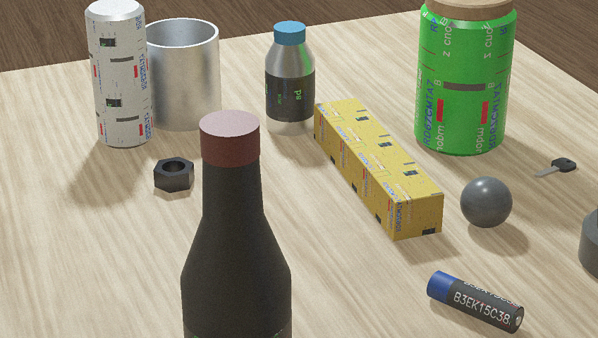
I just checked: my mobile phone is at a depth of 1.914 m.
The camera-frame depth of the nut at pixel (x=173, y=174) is 0.899 m.
